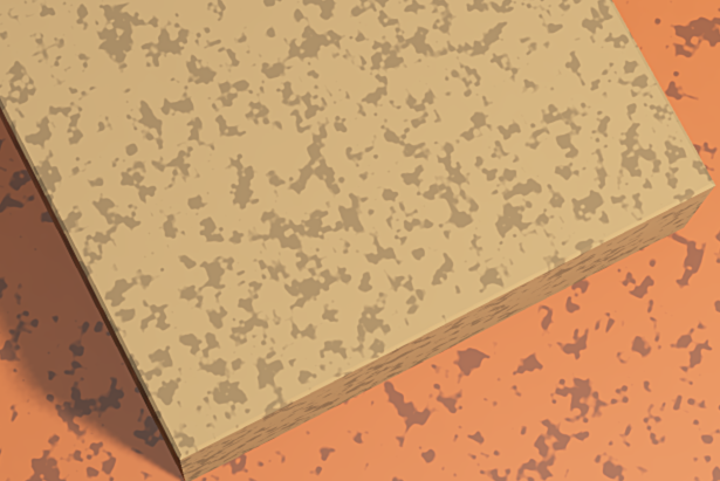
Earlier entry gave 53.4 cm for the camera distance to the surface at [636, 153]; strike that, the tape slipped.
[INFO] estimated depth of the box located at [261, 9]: 62.3 cm
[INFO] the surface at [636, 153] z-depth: 62 cm
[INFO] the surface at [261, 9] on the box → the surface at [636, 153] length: 8.8 cm
